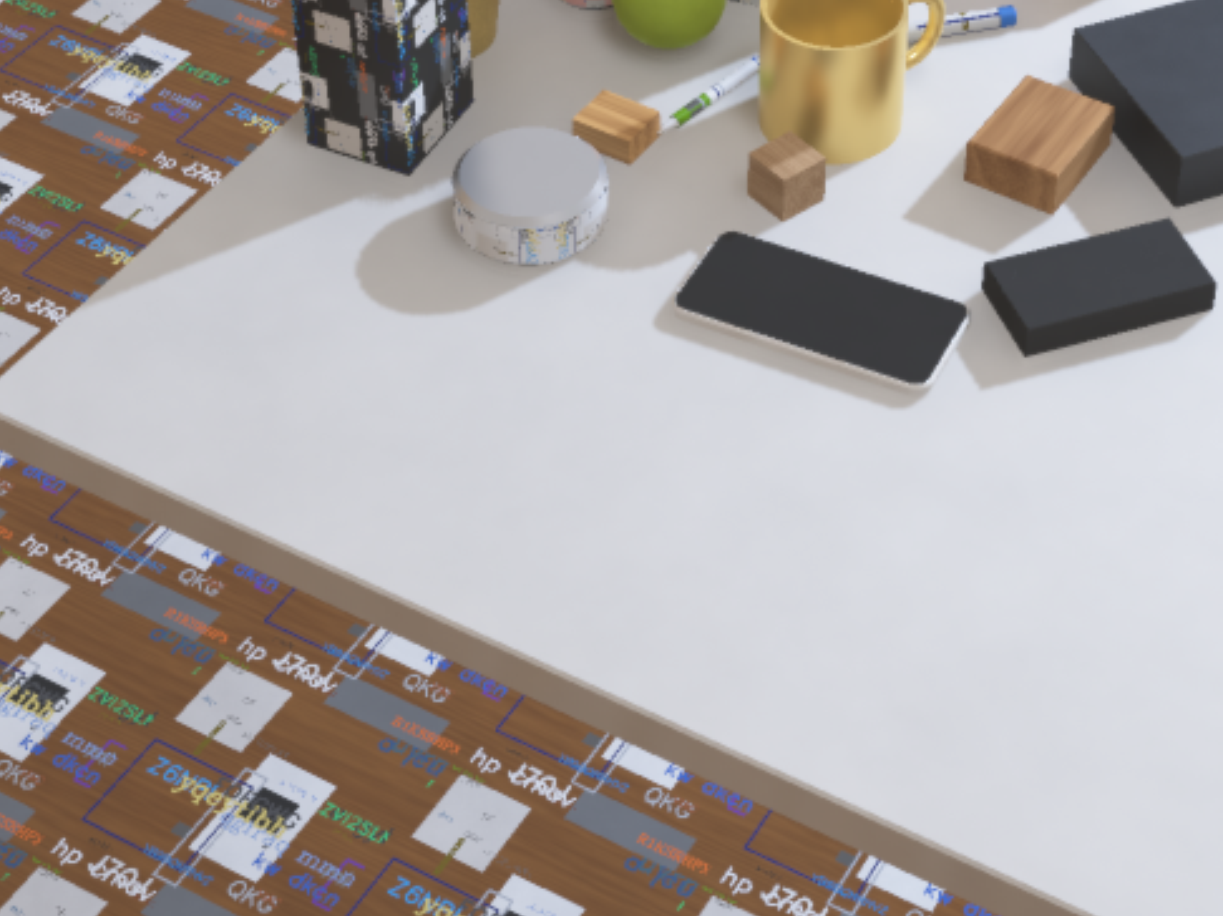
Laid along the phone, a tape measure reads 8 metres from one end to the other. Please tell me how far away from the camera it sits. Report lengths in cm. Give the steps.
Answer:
8 metres can't be right, so I'll go by the picture.
Real span ≈ 14.9 cm
Edges: (696, 269), (951, 354)
Apparent span = √((951 - 696)² + (354 - 269)²) = 269 px
Focal length ≈ 2760 px
Distance from the camera = focal length · real span / apparent span = 2760 · 14.9 / 269 = 152.9 cm
